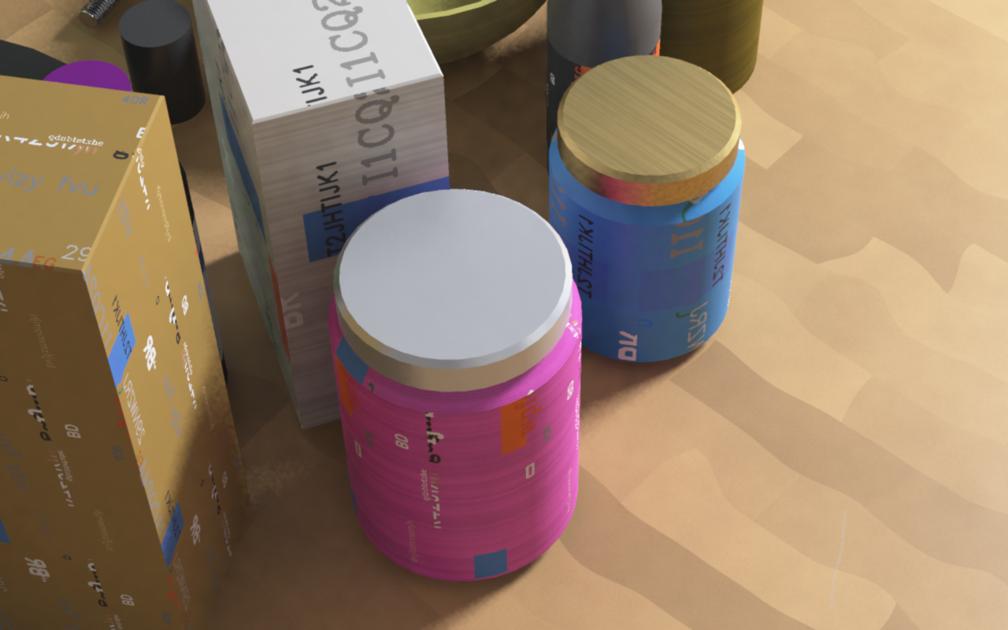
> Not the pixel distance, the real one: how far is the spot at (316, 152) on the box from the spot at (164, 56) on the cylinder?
The distance is about 20.3 centimetres.
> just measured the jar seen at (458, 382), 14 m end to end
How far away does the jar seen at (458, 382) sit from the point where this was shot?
Approximately 56.2 centimetres.
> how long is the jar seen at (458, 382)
That 14 m doesn't fit this picture. I'd estimate 13.6 centimetres.
